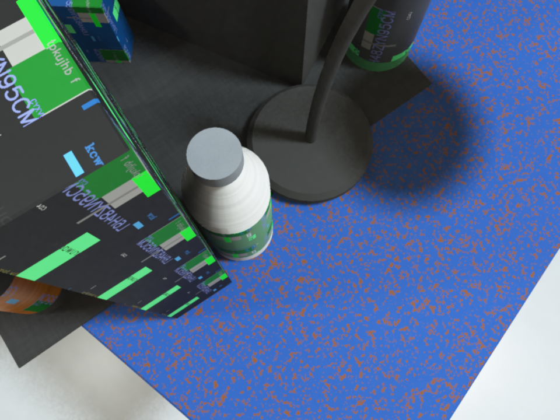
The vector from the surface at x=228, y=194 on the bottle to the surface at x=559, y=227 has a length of 317 mm.
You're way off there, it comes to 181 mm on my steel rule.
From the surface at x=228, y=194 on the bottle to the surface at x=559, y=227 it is 181 mm.
